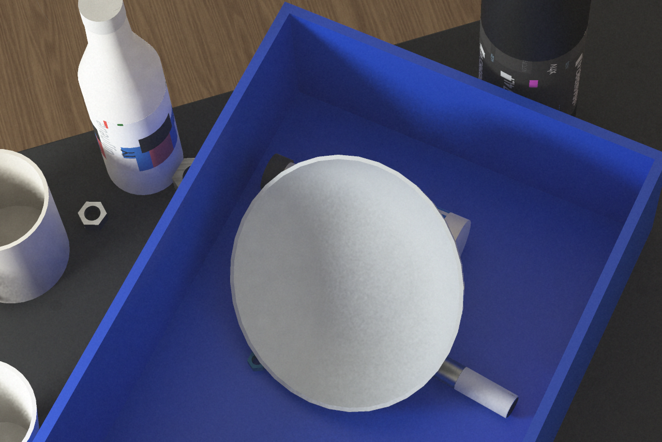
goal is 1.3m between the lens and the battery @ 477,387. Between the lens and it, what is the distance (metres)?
The battery @ 477,387 sits about 1.44m away.
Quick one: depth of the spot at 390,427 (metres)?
It's roughly 1.45m from the lens.
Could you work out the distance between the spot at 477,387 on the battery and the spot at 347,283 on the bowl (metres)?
Roughly 0.12m in a straight line.
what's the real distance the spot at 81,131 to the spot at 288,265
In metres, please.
That's roughly 1.08m.
